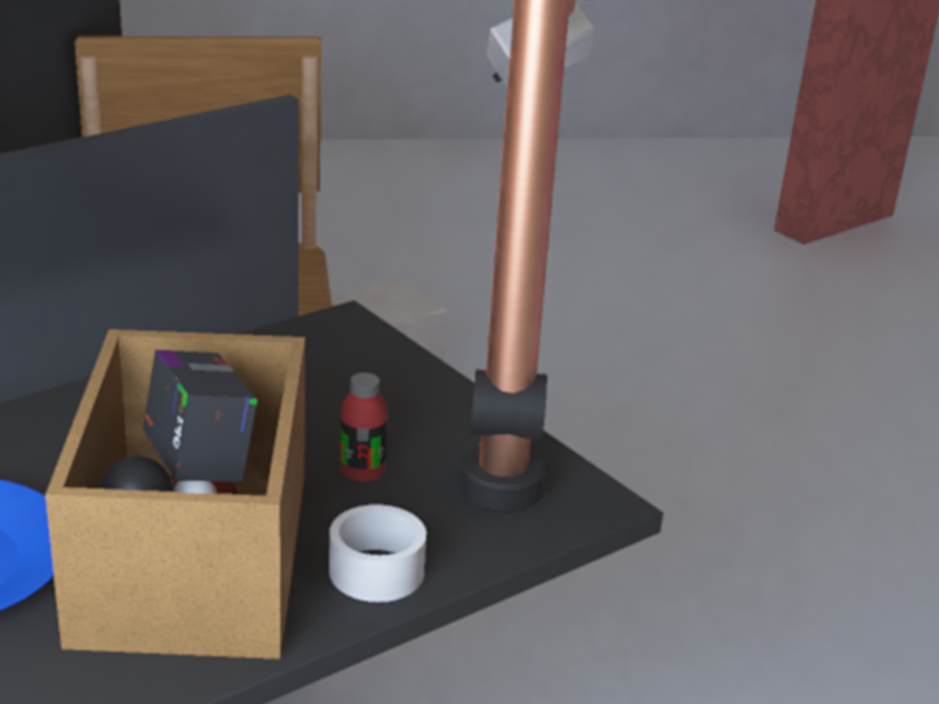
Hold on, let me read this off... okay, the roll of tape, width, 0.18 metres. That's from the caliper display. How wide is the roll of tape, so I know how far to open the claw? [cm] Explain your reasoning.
Real size = 18.0 cm (as stated)
So the width is 18.0 cm.
